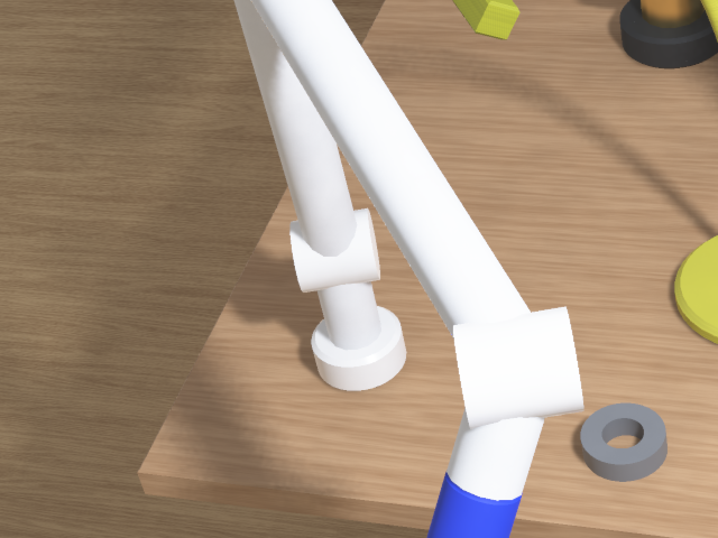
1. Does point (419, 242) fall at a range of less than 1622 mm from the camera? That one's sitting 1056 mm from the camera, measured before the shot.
yep
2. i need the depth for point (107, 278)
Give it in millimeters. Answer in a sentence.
The depth is 3146 mm.
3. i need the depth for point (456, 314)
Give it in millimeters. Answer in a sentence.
The depth is 1029 mm.
